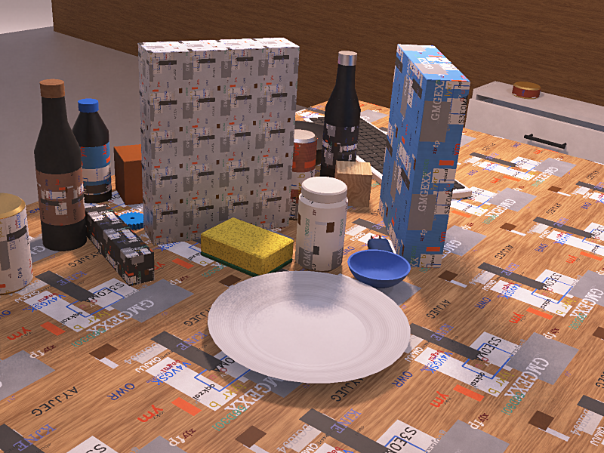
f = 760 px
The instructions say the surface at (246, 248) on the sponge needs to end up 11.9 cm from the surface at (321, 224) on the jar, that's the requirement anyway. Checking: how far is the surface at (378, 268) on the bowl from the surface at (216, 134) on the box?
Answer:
29.1 cm or so.
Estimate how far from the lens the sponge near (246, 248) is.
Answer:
102.6 cm.
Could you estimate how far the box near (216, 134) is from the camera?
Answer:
Maybe 105.7 cm.
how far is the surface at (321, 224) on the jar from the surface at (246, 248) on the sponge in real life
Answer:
I'd say 10.6 cm.
